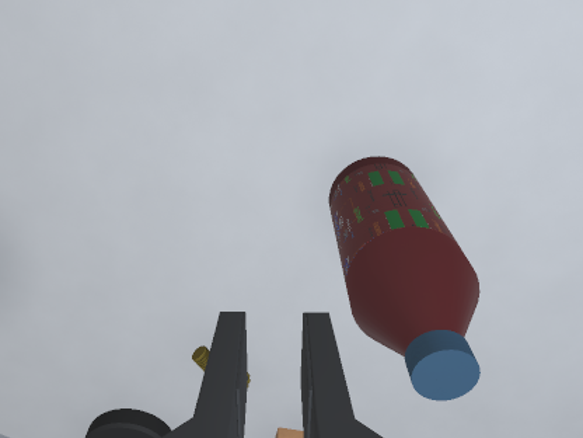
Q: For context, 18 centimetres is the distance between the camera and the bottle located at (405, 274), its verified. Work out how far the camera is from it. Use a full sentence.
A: Along the camera's viewing axis, the bottle located at (405, 274) is 18 centimetres out.
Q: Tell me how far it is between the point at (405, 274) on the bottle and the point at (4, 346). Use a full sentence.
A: Measured in 3D, the distance from the point at (405, 274) on the bottle to the point at (4, 346) is 27.7 centimetres.
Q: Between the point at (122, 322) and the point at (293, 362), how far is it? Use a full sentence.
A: The point at (293, 362) and the point at (122, 322) are 11.4 centimetres apart.
